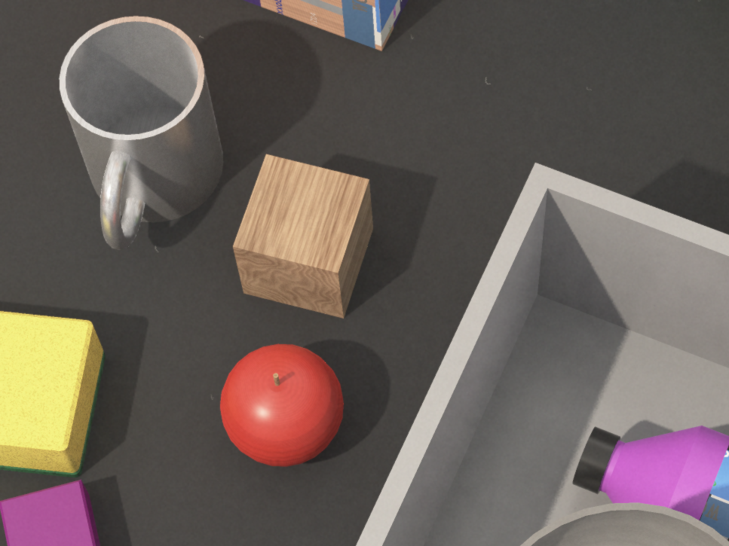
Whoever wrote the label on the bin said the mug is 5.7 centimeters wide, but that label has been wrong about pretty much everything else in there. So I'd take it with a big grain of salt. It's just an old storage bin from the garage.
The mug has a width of 6.9 centimeters.
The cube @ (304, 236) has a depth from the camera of 96.1 centimeters.
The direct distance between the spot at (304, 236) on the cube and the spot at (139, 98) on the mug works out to 14.5 centimeters.
